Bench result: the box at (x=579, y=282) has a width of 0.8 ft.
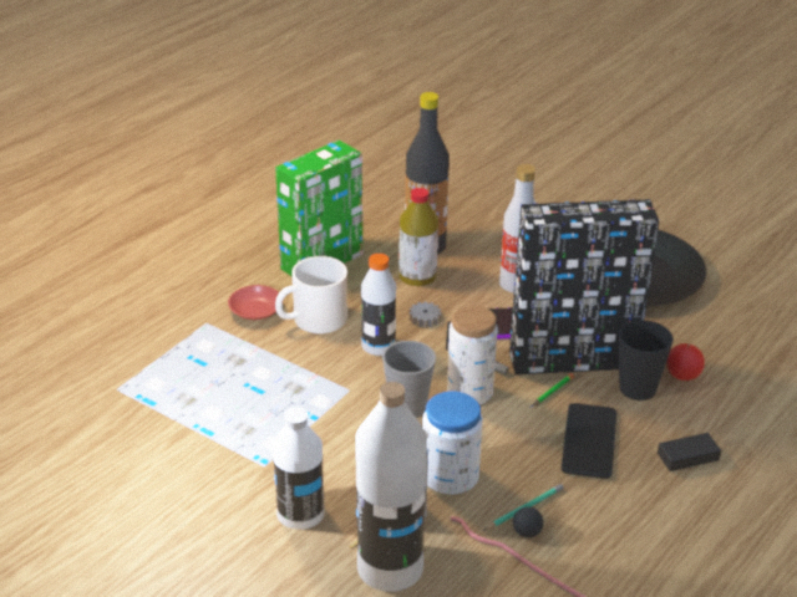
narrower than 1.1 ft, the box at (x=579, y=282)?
Yep

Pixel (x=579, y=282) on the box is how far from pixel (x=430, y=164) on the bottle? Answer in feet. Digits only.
1.5

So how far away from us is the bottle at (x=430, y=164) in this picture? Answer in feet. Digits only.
8.8

